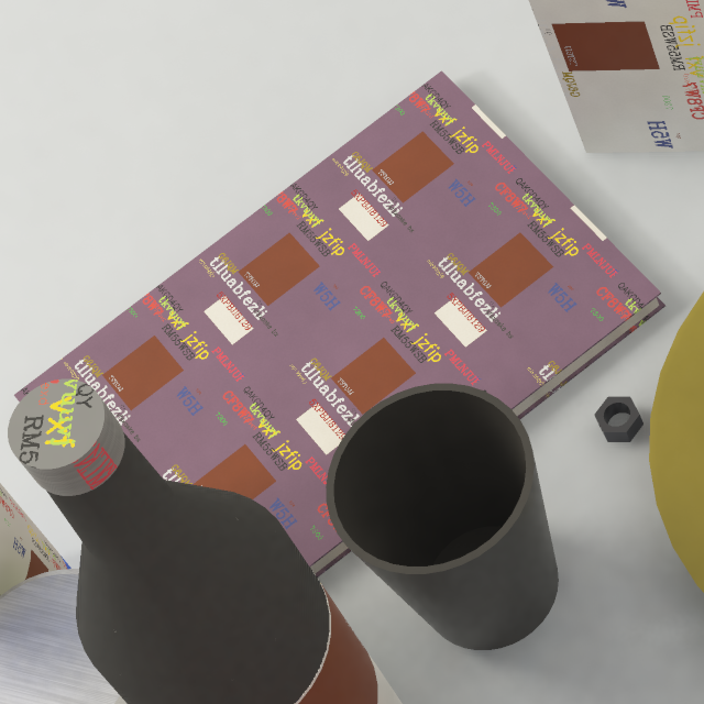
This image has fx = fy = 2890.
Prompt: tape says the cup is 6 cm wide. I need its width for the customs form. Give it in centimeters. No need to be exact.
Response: 6

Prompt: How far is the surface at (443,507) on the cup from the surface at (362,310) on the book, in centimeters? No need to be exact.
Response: 9

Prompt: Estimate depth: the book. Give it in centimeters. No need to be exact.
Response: 96

